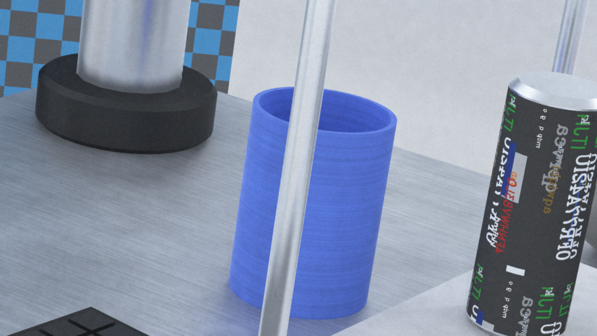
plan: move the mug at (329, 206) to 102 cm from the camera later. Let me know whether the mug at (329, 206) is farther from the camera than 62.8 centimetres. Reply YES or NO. YES
